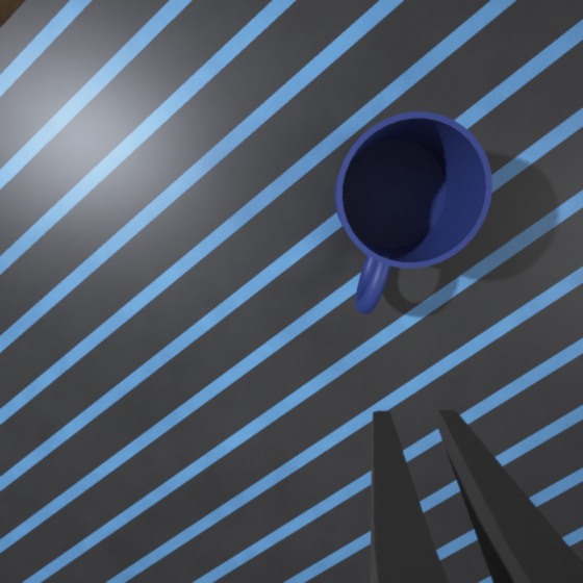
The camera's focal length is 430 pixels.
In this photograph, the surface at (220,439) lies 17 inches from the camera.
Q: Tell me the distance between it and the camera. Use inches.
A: The depth is 17 inches.
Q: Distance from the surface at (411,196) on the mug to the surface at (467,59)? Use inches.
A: Straight line: 4.5 inches.
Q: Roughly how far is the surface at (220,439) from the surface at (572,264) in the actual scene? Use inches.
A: I get 14.4 inches.
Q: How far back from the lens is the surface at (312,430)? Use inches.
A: 16.6 inches from the camera.
